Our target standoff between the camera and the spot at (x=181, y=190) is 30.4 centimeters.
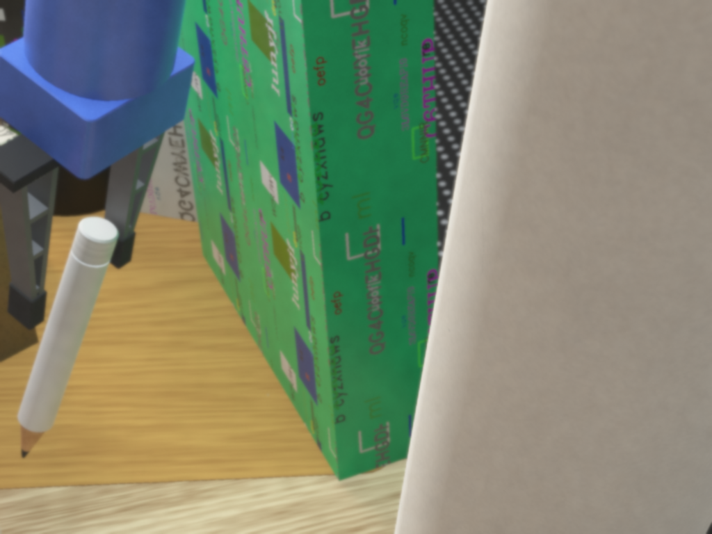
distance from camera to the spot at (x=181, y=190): 85.9 centimeters
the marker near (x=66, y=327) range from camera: 61.8 centimeters
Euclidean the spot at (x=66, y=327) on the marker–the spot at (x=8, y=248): 7.4 centimeters
